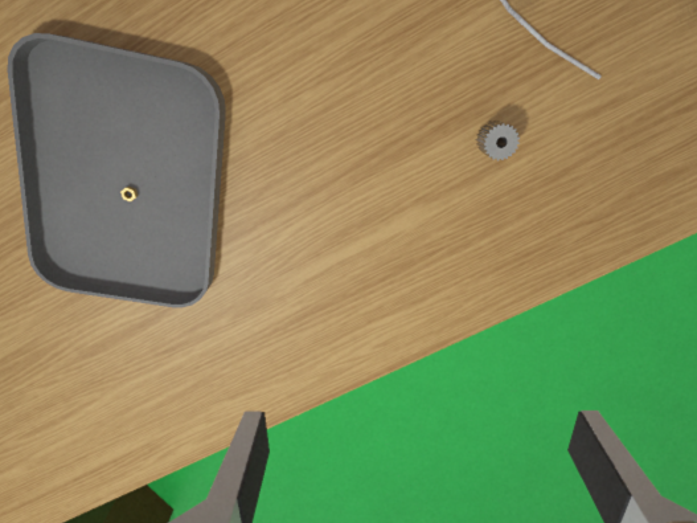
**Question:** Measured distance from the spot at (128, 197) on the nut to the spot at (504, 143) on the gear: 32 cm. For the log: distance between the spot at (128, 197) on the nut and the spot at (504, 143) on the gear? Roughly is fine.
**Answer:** 32 cm

